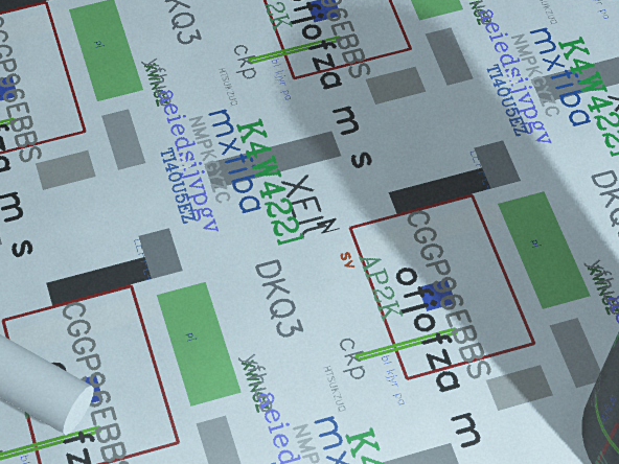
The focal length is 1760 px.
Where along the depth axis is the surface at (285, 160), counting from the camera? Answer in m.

About 0.865 meters.

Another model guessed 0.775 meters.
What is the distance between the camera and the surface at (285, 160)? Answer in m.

About 0.865 meters.

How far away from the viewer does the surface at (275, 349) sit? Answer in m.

About 0.817 meters.

